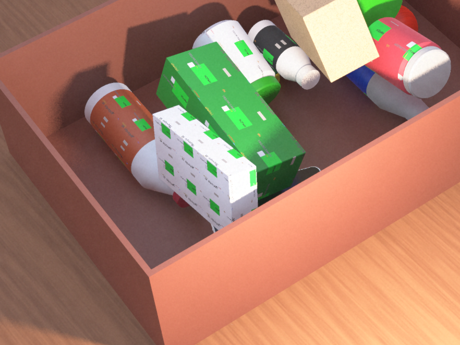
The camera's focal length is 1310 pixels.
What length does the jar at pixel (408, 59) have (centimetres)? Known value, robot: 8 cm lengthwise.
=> 8 cm
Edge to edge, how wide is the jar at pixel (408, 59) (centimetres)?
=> 5 cm
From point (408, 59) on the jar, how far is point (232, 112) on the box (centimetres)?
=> 17 cm
